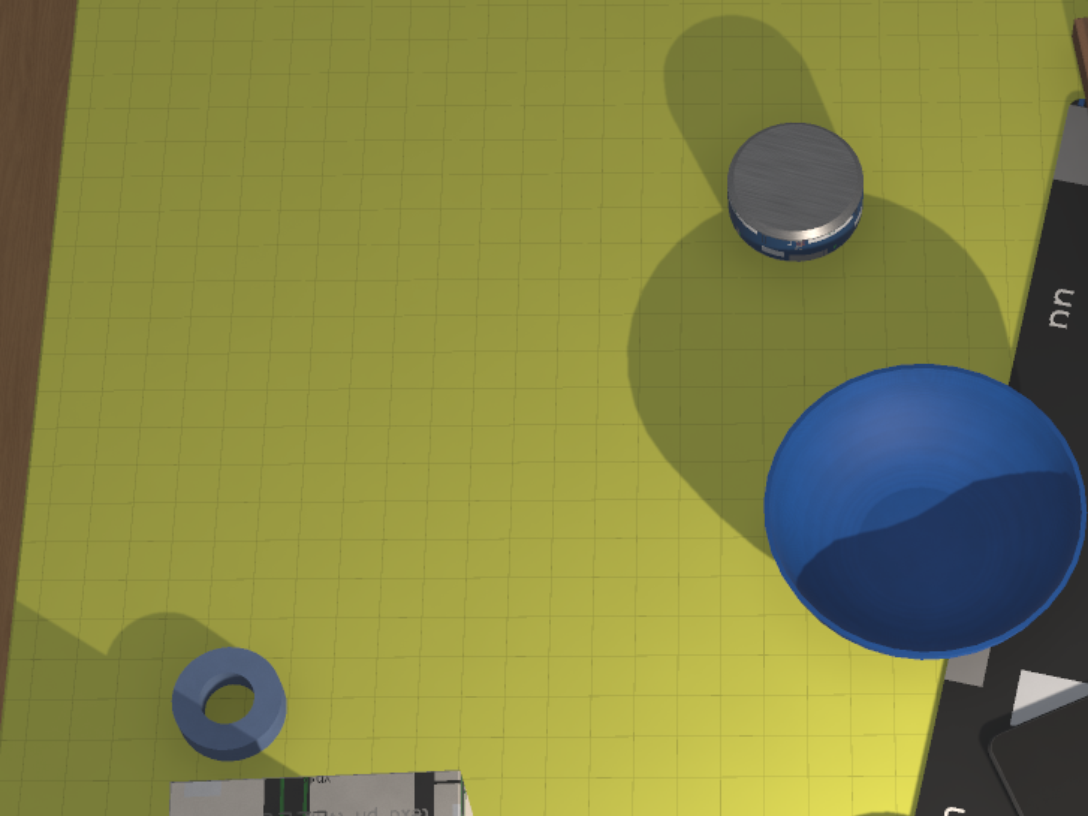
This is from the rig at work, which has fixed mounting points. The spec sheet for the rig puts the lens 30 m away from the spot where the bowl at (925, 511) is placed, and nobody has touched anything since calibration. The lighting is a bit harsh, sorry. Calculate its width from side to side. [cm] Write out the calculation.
30 m can't be right, so I'll go by the picture.
Distance from the camera ≈ 181.9 cm
Edge pixels: (815, 401), (1033, 619)
Size in the image = √((1033 − 815)² + (619 − 401)²) = 308 px
Focal length ≈ 3100 px
Real size = distance from the camera × size in the image / focal length = 181.9 × 308 / 3100 = 18.1 cm
